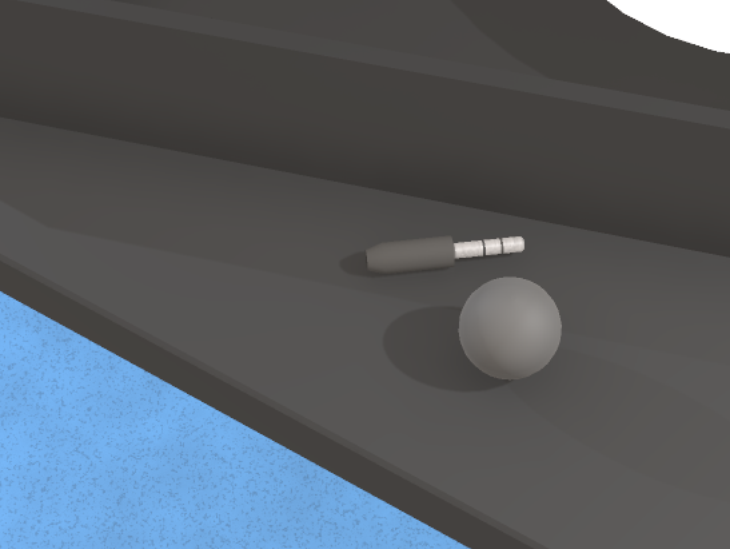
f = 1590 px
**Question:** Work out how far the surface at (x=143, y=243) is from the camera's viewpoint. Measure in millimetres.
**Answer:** 671 millimeters

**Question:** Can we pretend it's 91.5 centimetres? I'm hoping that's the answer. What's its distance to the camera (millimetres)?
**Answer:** 671 millimeters

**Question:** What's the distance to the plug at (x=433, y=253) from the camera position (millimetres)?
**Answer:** 652 millimeters

